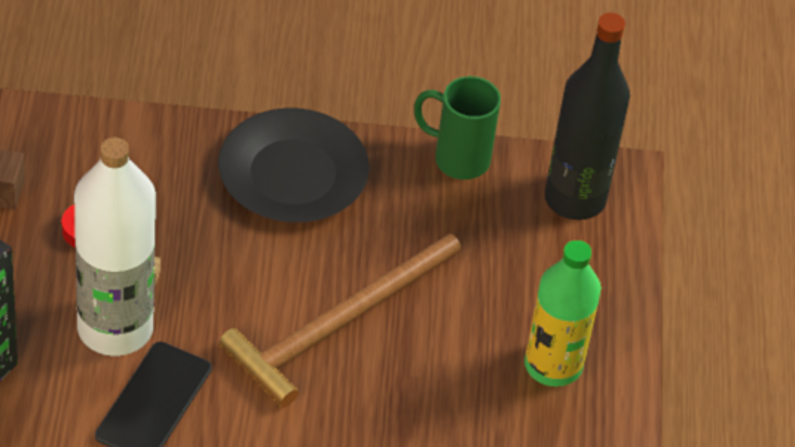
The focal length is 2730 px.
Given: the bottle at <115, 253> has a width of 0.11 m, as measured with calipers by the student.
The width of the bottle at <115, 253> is 0.11 m.
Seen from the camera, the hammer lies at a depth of 4.06 m.
